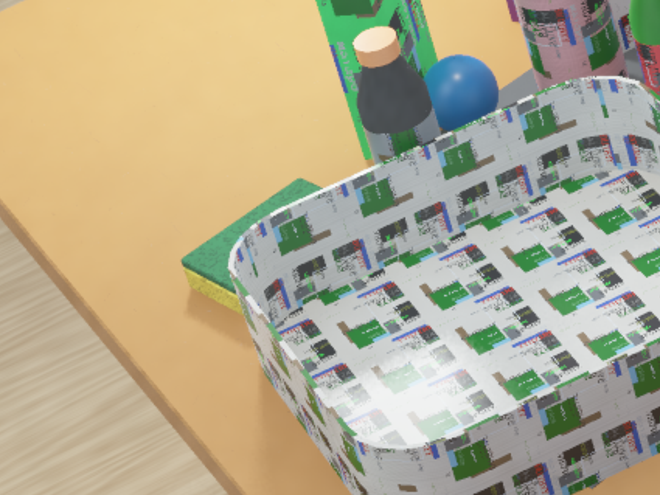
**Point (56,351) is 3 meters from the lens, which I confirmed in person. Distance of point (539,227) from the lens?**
It's 2.06 meters away.

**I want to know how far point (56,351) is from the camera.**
The answer is 3 meters.

